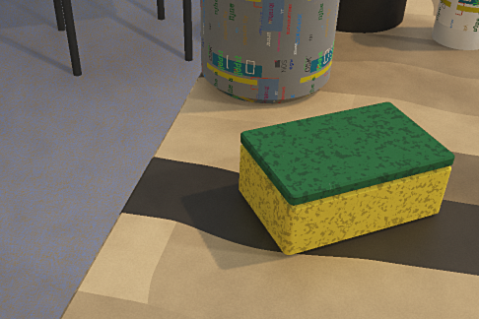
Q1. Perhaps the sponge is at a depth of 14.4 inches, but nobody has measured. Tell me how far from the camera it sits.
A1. Approximately 10.9 inches.

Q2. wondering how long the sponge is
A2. I'd say 4 inches.

